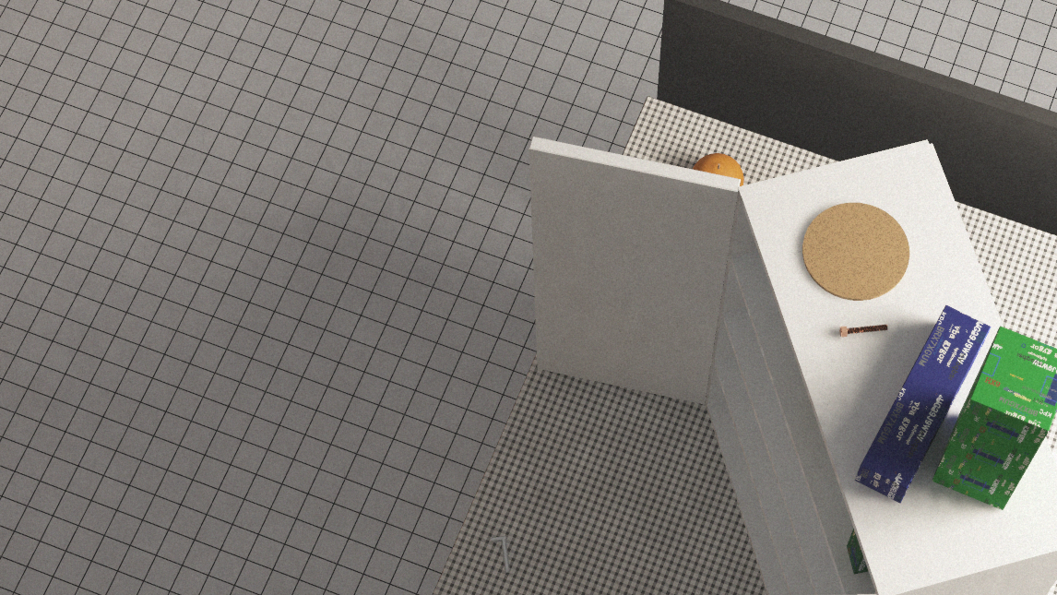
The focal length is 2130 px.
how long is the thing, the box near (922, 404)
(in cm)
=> approximately 18 centimetres
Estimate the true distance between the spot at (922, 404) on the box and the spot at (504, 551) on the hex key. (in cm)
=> approximately 70 centimetres
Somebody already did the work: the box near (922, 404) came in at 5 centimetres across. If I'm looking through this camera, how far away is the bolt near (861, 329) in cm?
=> approximately 215 centimetres
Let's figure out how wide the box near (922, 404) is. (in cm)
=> 5 centimetres
